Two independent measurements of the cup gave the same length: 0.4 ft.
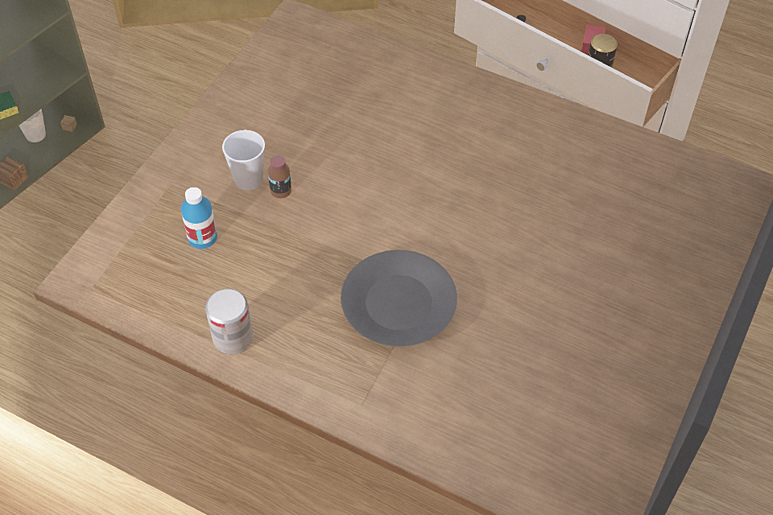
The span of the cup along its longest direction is 0.4 ft.
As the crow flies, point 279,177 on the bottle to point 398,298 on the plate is 1.2 ft.
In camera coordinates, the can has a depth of 6.6 ft.
